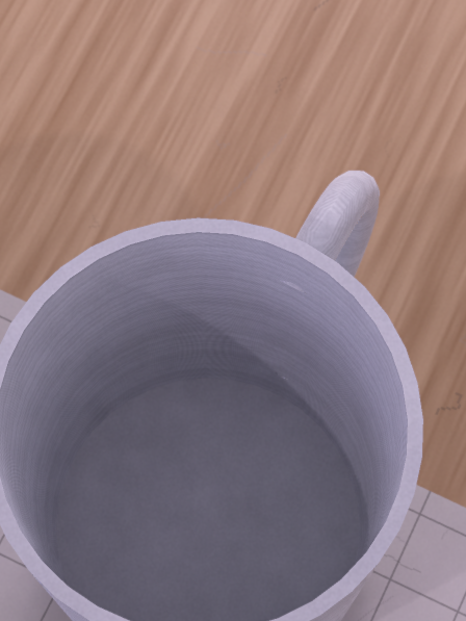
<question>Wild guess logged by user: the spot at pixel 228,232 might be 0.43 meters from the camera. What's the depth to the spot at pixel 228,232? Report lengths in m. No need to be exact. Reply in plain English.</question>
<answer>It's about 0.29 meters away.</answer>
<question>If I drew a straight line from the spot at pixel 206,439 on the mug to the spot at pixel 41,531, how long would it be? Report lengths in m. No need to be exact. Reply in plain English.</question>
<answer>0.06 meters or so.</answer>
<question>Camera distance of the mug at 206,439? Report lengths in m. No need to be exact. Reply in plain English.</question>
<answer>Close to 0.39 meters.</answer>
